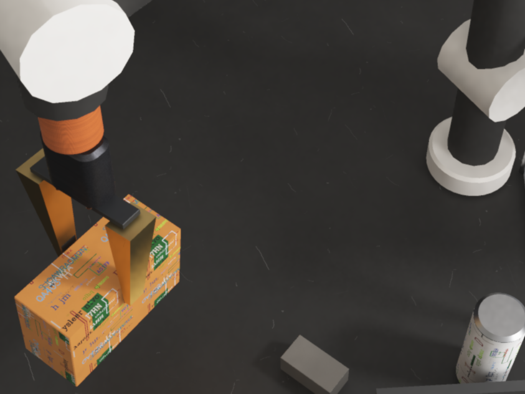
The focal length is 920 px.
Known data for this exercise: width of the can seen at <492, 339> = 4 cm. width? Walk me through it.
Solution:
Real span = 4.0 cm (as stated)
Answer: 4.0 cm
